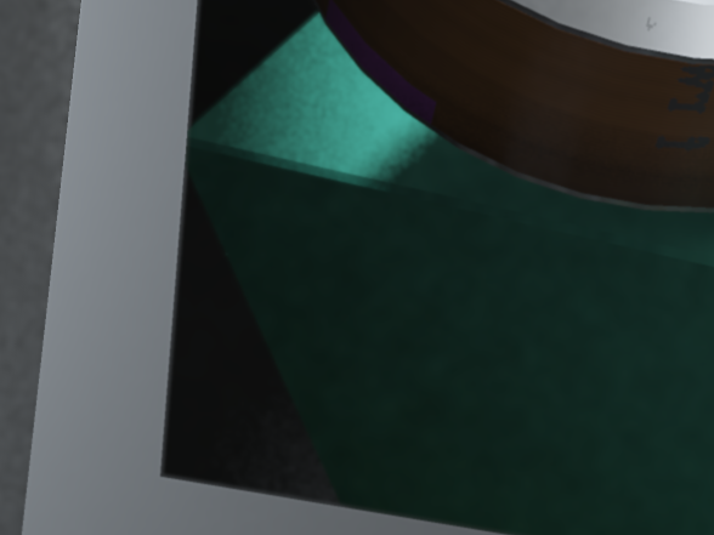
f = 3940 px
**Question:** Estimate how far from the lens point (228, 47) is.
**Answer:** 25 in.

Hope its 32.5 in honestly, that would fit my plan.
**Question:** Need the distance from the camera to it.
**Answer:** 25 in.

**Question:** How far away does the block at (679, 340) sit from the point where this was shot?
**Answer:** 18.2 in.

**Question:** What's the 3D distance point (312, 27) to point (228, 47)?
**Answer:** 4.5 in.

